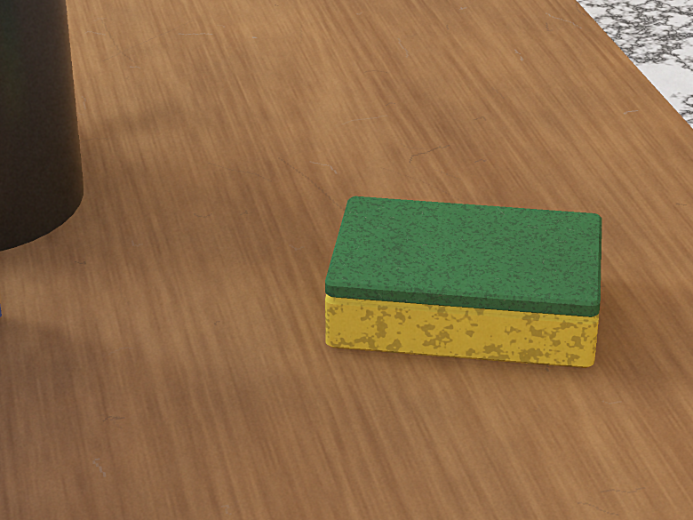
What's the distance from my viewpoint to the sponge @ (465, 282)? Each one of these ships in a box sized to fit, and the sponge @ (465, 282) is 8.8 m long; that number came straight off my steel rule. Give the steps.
8.8 m can't be right, so I'll go by the picture.
Physical size ≈ 8.8 cm
Endpoints: (328, 270), (600, 291)
Size in the image = √((600 - 328)² + (291 - 270)²) = 273 px
Focal length ≈ 1660 px
Depth = focal length × physical size / size in the image = 1660 × 8.8 / 273 = 53.5 cm
